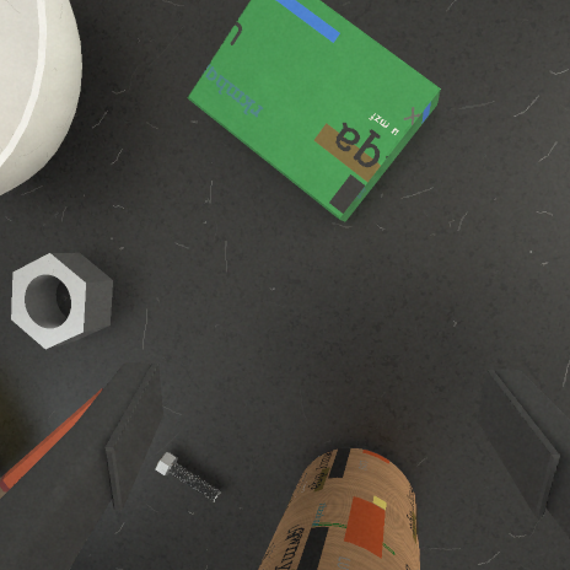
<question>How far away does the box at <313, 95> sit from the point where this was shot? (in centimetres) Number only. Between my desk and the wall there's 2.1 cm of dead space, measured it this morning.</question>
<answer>18.1</answer>
